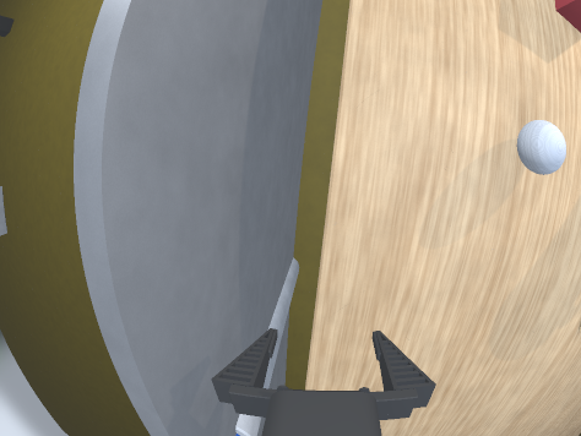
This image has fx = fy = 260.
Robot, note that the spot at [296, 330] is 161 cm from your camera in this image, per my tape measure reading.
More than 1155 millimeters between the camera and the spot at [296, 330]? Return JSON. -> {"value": true}
